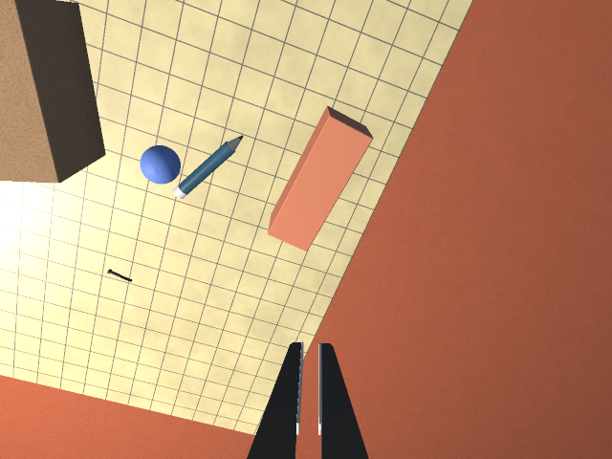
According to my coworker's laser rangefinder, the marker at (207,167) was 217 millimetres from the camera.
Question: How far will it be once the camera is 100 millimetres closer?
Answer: That comes to 117 millimetres.

